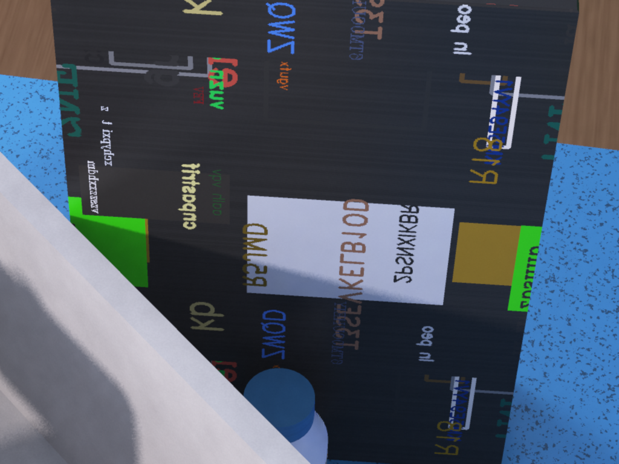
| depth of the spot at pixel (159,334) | 86.9 centimeters. |
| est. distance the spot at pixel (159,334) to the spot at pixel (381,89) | 13 centimeters. |
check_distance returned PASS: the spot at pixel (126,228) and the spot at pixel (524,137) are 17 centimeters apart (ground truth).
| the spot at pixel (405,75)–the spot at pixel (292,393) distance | 17 centimeters. |
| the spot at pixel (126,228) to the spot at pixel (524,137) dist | 17 centimeters. |
